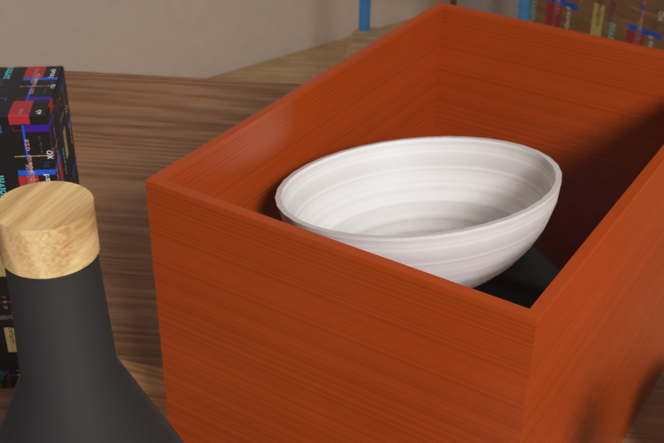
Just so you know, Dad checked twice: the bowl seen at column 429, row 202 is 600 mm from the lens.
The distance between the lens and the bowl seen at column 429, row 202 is 600 mm.
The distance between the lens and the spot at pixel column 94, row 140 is 1007 mm.
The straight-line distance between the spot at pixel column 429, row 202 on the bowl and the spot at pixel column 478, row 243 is 125 mm.
